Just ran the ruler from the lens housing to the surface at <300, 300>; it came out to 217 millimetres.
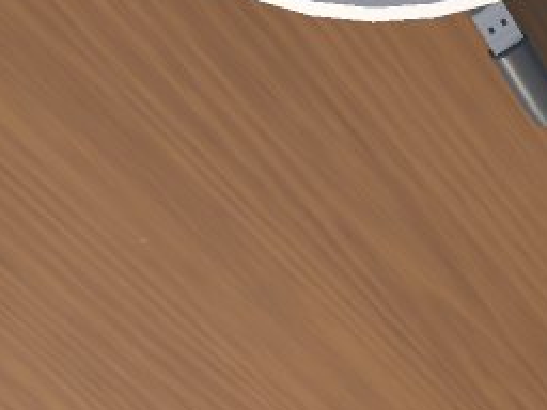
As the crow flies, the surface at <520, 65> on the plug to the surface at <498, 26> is 11 millimetres.
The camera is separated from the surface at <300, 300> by 217 millimetres.
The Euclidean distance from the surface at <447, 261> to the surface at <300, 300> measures 46 millimetres.
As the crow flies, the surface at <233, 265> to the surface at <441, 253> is 62 millimetres.
